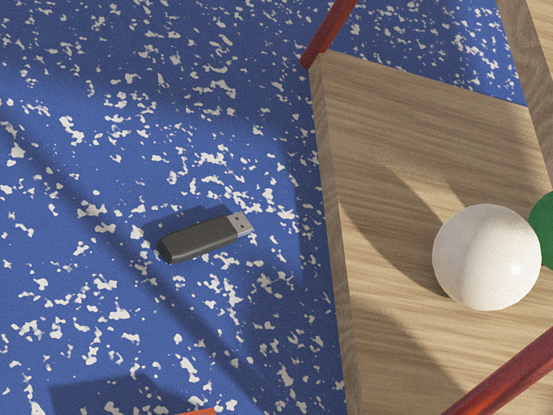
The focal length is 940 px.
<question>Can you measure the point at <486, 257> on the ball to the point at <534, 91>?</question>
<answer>12.5cm.</answer>
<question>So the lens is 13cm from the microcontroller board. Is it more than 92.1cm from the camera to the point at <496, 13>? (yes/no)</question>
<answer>No.</answer>
